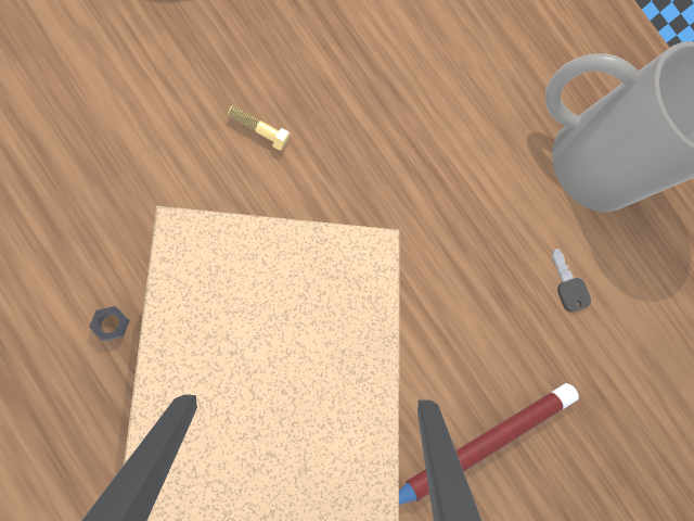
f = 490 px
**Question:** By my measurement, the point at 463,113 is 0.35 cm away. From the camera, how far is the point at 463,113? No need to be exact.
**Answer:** Roughly 0.35 m. The 0.35 cm figure must have the wrong number or unit.

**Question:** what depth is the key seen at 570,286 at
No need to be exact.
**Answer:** 0.33 m

